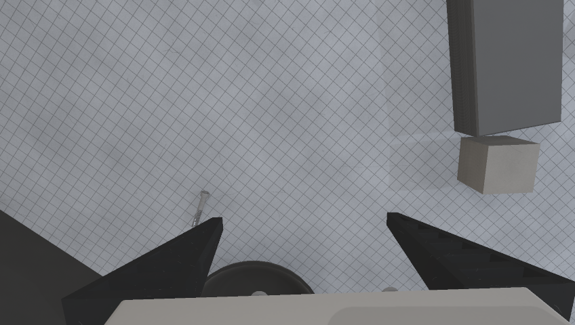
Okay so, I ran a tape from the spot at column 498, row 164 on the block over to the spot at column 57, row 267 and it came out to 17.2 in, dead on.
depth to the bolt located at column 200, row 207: 9.1 in
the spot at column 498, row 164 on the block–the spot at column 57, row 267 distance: 17.2 in
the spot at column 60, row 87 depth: 8.5 in
